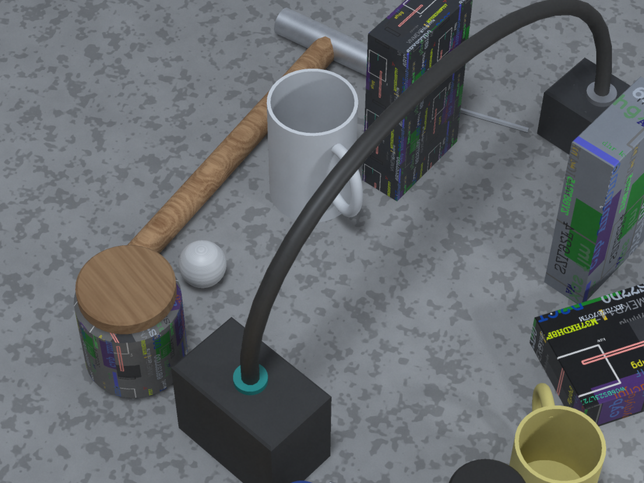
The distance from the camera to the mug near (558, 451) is 120 centimeters.
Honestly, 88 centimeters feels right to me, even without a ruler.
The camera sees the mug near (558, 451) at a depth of 120 centimeters.
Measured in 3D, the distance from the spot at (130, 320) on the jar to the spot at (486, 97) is 45 centimeters.
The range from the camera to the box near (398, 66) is 124.7 centimeters.
